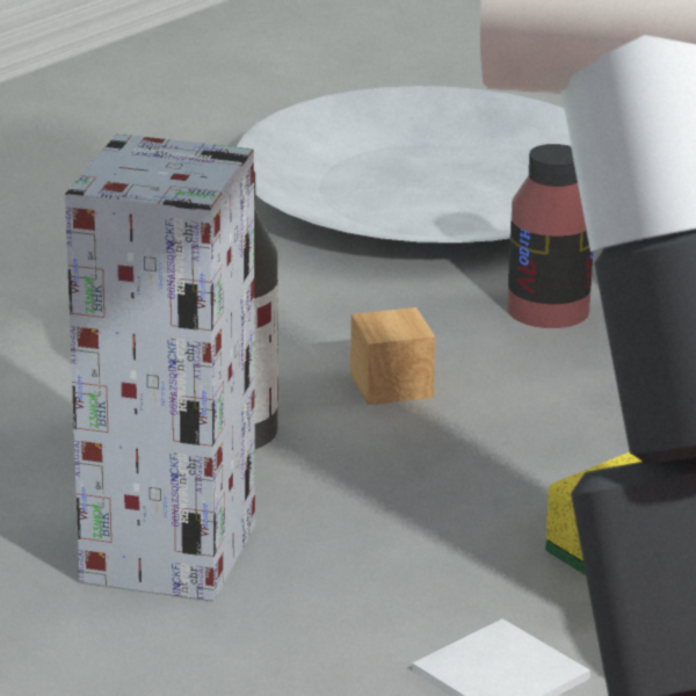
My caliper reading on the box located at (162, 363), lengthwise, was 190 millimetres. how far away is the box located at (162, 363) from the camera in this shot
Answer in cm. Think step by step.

Real size ≈ 19.0 cm (from the question)
Edge pixels: (159, 138), (161, 593)
Size in the image = √((161 − 159)² + (593 − 138)²) = 455 px
Focal length ≈ 2700 px
Depth = focal length × real size / size in the image = 2700 × 19.0 / 455 = 112.7 cm
